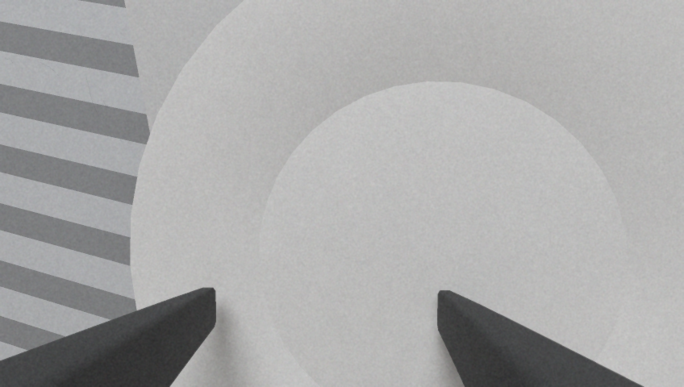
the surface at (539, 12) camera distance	123 millimeters
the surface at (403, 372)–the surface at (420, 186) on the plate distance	78 millimeters
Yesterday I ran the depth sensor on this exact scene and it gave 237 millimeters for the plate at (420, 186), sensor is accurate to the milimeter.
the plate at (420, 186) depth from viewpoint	237 millimeters
